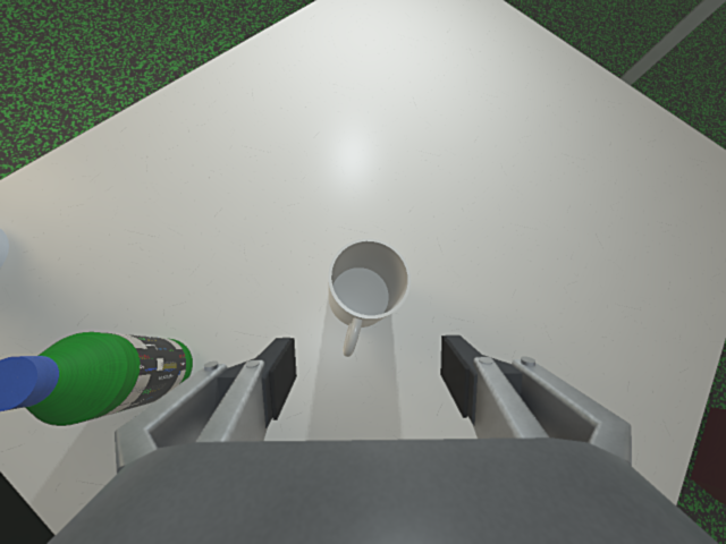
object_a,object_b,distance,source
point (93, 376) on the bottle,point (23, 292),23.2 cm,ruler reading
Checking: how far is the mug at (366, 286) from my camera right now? About 34.5 cm
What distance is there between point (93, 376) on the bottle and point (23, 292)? 23.2 cm
